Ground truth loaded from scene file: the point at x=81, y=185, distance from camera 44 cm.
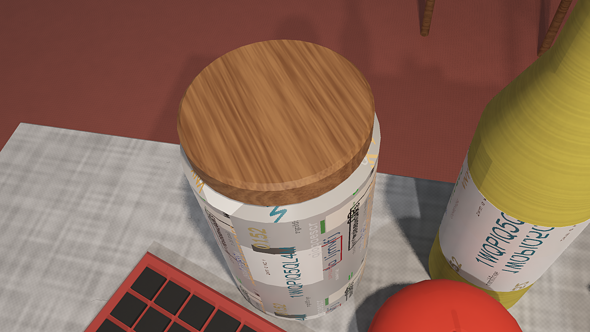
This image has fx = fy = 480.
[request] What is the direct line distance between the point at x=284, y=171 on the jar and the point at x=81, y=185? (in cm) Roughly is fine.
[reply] 30
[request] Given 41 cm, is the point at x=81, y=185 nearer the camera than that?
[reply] No.
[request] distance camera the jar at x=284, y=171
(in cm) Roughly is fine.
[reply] 21
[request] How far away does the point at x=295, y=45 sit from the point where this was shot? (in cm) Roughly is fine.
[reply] 26
